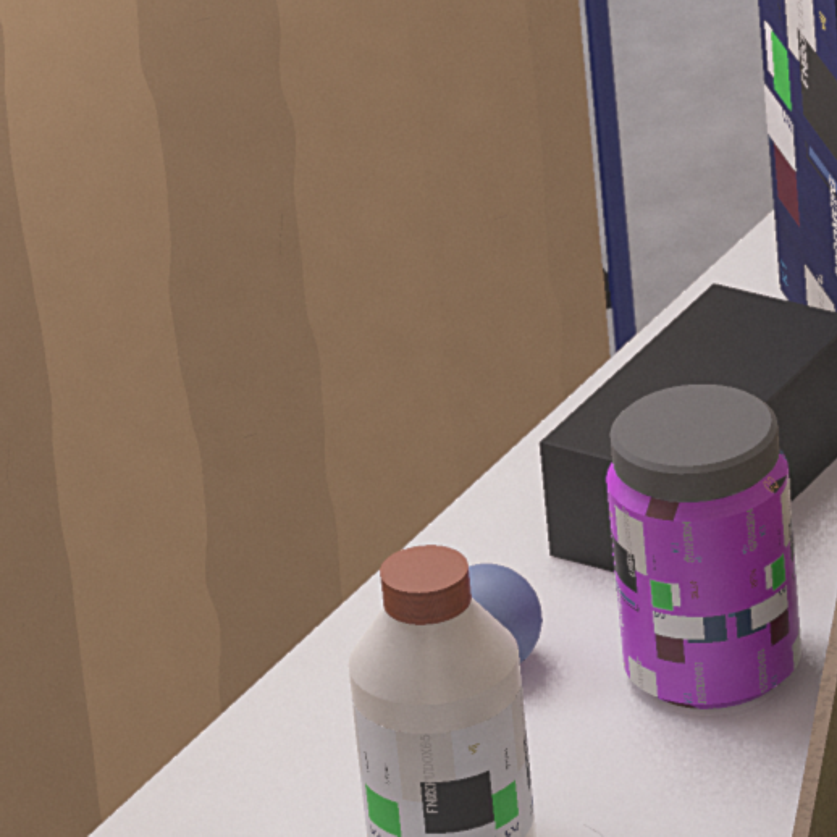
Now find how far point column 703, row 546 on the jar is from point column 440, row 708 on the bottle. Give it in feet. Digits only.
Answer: 0.5
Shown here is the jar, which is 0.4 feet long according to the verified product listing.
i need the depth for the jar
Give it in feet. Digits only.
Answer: 9.6
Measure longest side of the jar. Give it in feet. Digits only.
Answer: 0.4
